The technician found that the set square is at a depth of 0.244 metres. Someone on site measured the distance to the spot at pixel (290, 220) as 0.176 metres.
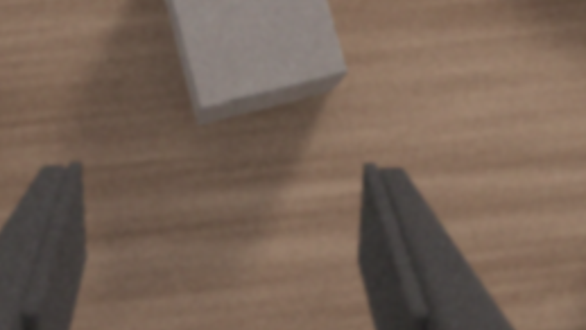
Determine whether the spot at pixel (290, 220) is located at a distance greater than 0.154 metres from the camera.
yes

